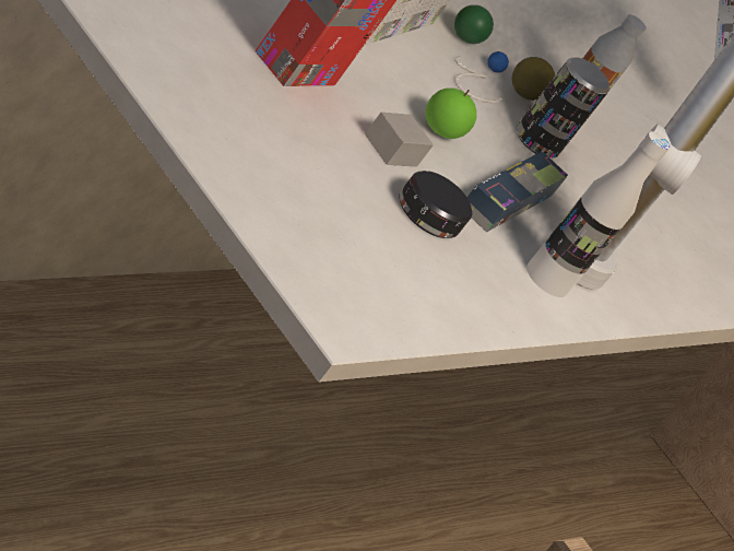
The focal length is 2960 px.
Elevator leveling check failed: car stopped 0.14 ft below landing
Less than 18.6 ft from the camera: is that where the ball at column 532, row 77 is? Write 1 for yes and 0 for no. 1
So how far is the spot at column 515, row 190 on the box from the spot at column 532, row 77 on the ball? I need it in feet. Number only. 1
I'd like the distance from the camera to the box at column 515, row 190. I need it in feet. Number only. 11.7
